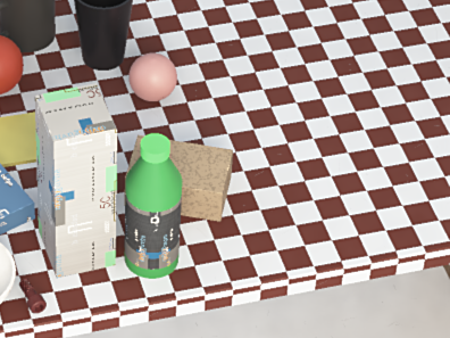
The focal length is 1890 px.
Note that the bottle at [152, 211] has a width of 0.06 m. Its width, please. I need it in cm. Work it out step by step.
True size ~ 6.0 cm, as given
So the width is 6.0 cm.
